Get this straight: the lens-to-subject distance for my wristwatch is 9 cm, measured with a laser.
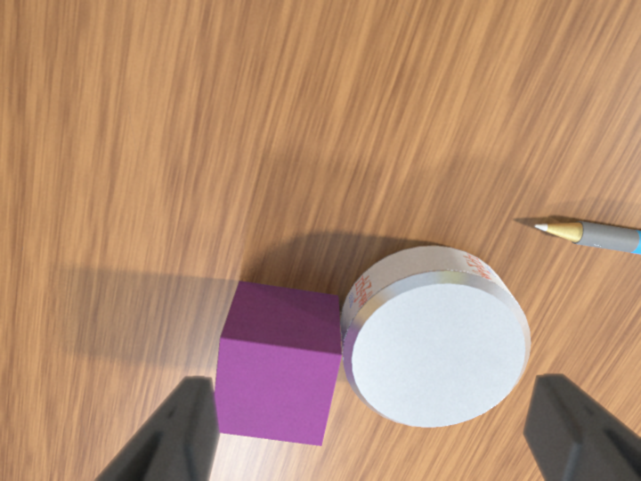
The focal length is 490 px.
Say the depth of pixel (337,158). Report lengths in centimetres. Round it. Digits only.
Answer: 22
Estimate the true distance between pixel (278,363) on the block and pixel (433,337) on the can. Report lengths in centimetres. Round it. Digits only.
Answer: 7
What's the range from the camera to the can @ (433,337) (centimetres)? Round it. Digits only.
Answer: 22
